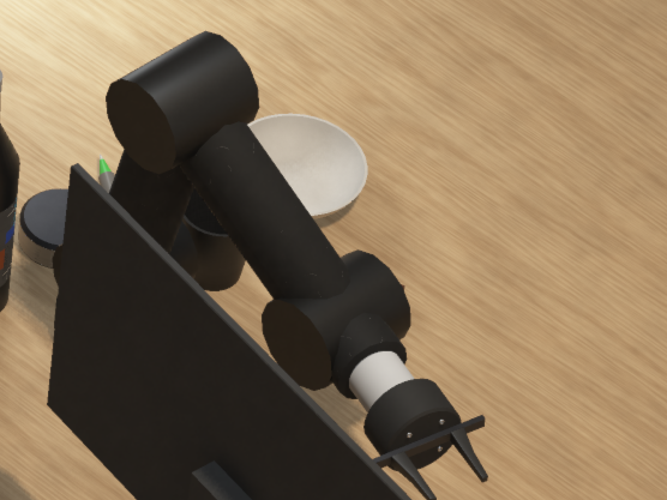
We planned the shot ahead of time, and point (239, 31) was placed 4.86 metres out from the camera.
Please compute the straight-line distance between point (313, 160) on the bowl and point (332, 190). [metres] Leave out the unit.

0.05

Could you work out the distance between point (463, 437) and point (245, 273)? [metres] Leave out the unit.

0.47

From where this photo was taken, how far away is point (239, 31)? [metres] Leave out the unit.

4.86

